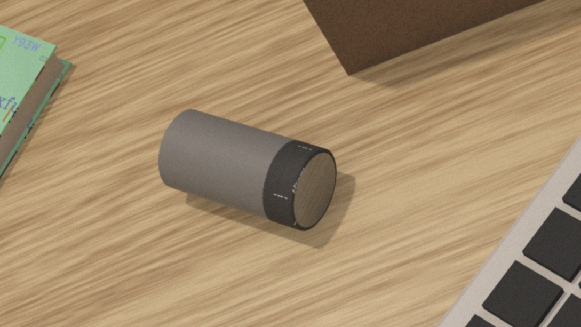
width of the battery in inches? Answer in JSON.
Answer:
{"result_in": 1}
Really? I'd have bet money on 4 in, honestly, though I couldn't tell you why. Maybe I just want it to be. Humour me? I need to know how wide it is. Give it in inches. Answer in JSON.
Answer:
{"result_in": 1}
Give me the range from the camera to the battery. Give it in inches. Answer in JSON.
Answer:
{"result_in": 18}
